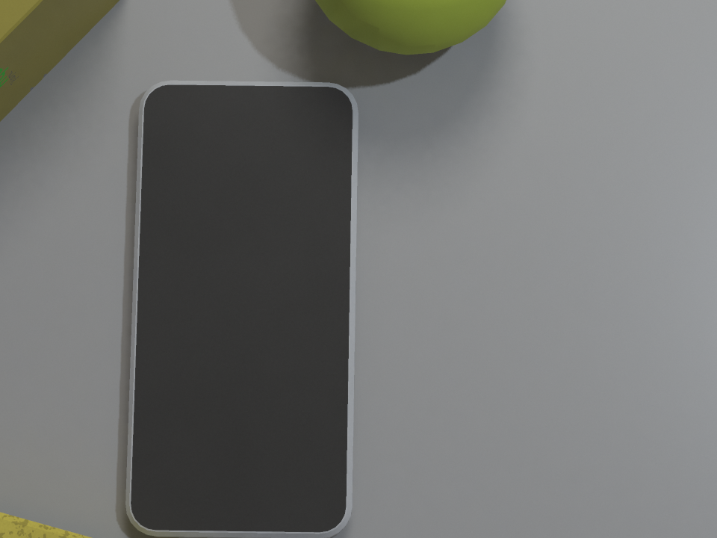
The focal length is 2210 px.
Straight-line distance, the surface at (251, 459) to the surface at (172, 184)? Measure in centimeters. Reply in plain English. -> The straight-line distance between the surface at (251, 459) and the surface at (172, 184) is 10.1 centimeters.
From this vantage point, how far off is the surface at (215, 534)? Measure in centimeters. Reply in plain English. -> Seen from the camera, the surface at (215, 534) lies at a depth of 75.4 centimeters.
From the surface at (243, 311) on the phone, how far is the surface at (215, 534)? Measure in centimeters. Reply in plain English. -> From the surface at (243, 311) on the phone to the surface at (215, 534) it is 7.7 centimeters.
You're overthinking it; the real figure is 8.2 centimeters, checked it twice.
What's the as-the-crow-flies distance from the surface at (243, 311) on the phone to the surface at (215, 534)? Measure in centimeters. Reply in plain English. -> Going straight from the surface at (243, 311) on the phone to the surface at (215, 534) covers 8.2 centimeters.
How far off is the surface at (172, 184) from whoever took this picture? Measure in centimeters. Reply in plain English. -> The distance from the camera to the surface at (172, 184) is 82 centimeters.
